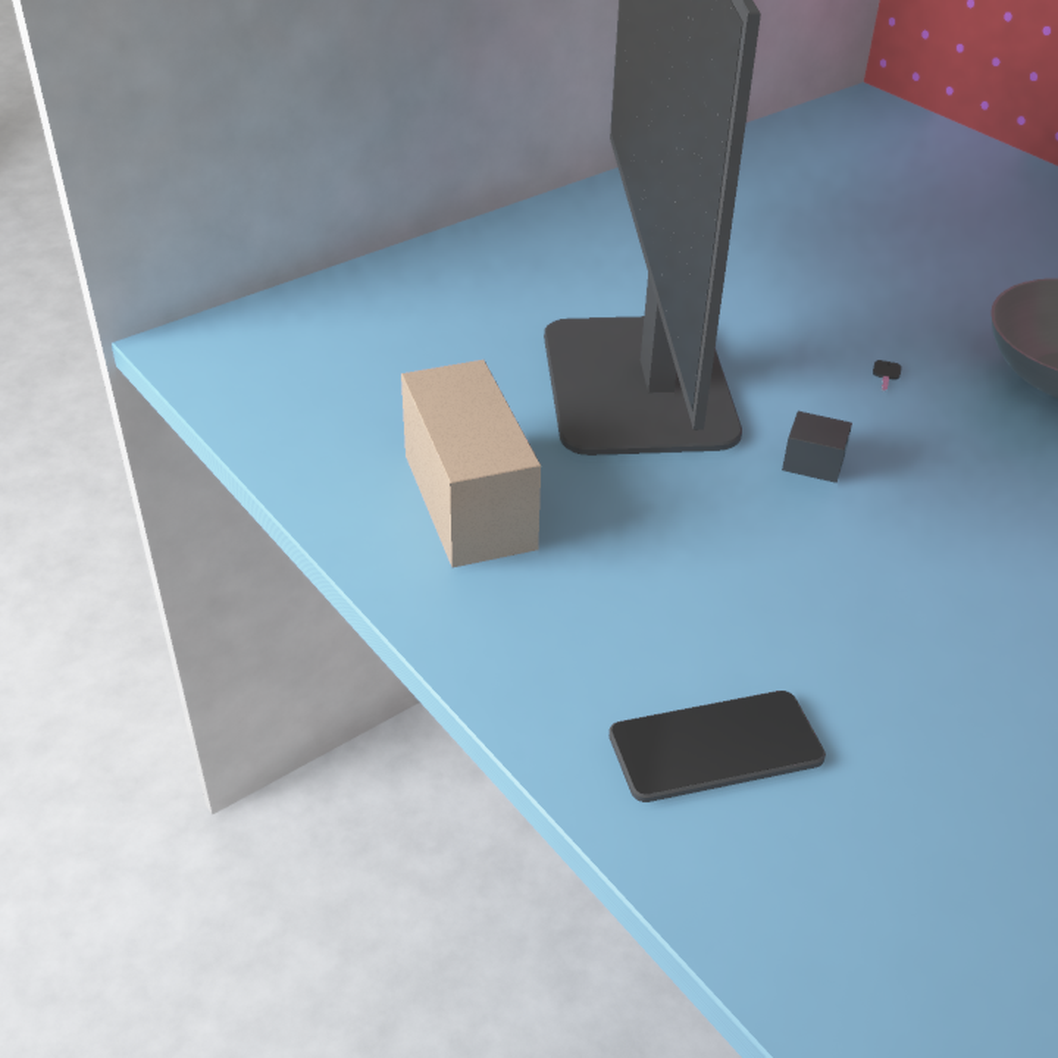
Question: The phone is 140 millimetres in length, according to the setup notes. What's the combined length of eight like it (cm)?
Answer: Going by the figure you gave, it's 112 centimetres.

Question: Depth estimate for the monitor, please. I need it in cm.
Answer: The camera is 98.4 centimetres from the monitor.

